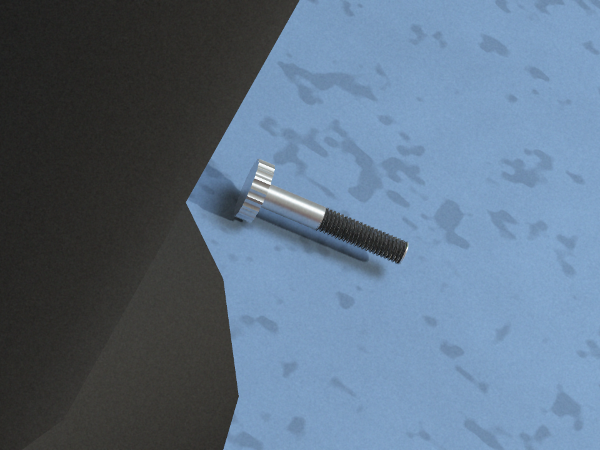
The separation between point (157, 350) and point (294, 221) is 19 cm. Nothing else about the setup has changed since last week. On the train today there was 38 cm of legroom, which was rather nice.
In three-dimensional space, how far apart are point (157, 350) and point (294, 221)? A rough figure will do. It comes to 19 cm.
